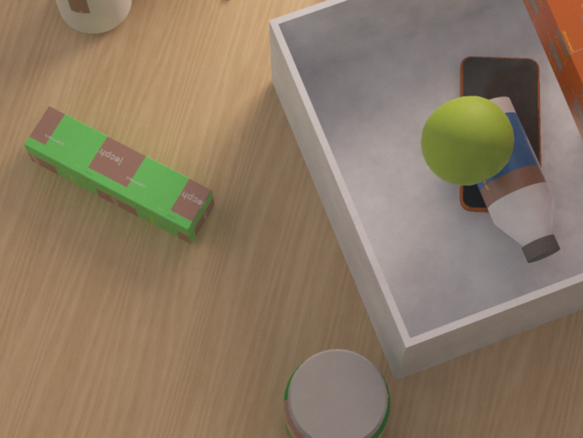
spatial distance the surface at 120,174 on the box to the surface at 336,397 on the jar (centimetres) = 28.1
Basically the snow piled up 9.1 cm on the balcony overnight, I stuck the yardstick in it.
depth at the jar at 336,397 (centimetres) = 106.4
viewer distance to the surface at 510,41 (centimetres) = 126.4
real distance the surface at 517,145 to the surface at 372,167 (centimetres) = 13.6
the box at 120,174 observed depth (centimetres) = 118.3
